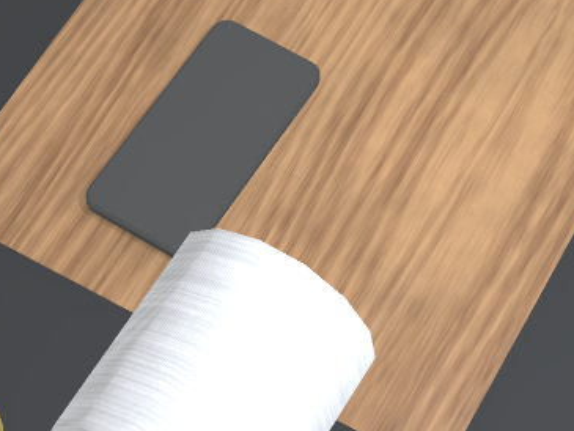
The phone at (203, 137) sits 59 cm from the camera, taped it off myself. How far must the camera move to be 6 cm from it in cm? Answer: 53 cm
